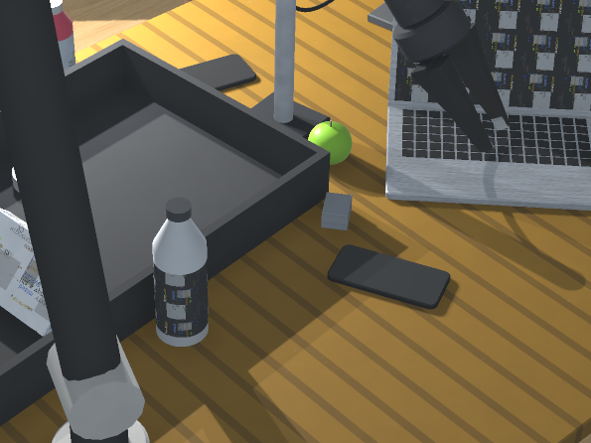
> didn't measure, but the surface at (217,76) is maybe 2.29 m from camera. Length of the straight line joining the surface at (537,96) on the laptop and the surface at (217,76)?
0.47 m
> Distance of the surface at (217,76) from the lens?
2.33 m
